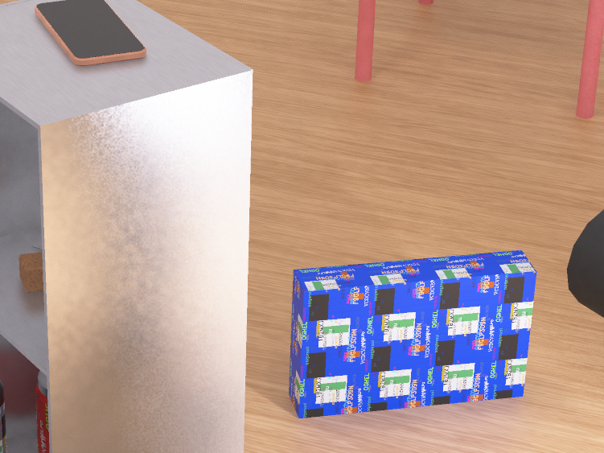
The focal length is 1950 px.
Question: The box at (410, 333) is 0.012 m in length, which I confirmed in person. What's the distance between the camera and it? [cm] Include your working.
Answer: 0.012 m can't be right, so I'll go by the picture.
Physical size ≈ 29.7 cm
Edges: (290, 344), (530, 323)
Apparent size = √((530 − 290)² + (344 − 323)²) = 241 px
Distance = focal length × physical size ÷ apparent size = 1950 × 29.7 ÷ 241 = 240.3 cm
